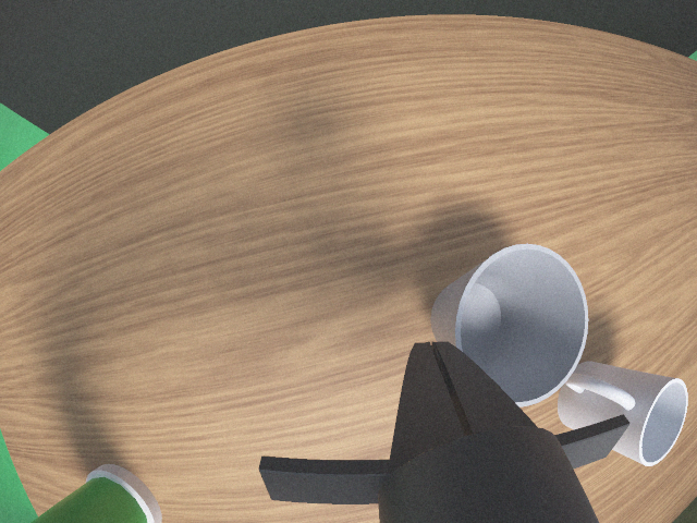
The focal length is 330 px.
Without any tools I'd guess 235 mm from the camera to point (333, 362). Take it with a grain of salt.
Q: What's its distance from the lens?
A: The camera is 243 mm from point (333, 362).
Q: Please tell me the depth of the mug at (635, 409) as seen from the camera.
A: Looks like 150 mm.
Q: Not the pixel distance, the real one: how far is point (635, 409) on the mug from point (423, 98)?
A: Around 314 mm.
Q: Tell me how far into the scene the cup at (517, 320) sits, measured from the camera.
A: It's about 224 mm away.
